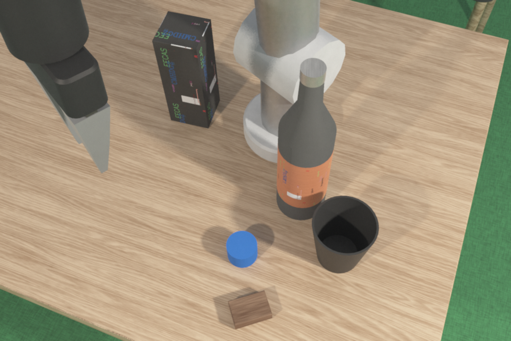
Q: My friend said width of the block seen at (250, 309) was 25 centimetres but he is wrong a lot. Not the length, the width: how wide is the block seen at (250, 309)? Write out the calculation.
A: Depth ≈ 77.5 cm
Endpoints: (231, 315), (269, 304)
Span in the image = √((269 − 231)² + (315 − 304)²) = 40 px
Focal length ≈ 560 px
Actual span = depth × span in the image ÷ focal length = 77.5 × 40 ÷ 560 = 5.5 cm
